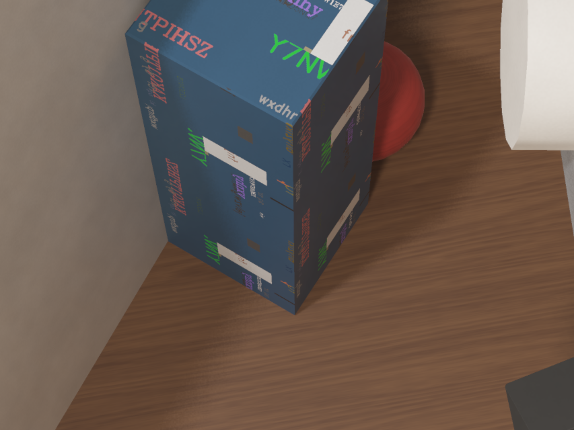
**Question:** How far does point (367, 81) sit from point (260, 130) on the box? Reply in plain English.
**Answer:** They're about 6.9 cm apart.

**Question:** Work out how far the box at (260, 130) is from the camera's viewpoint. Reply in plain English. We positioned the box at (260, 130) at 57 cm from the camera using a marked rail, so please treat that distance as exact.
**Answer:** That's given as 57 cm.

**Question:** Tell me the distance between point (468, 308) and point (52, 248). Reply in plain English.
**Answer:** I get 22.6 cm.

